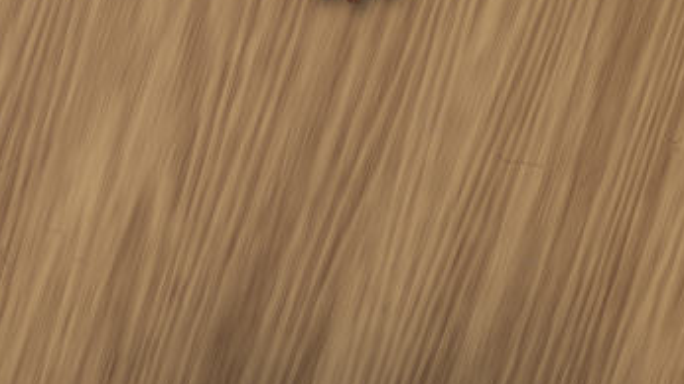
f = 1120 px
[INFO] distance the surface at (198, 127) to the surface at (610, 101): 5 inches
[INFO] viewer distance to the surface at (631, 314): 13 inches
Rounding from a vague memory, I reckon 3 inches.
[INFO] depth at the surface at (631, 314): 13 inches
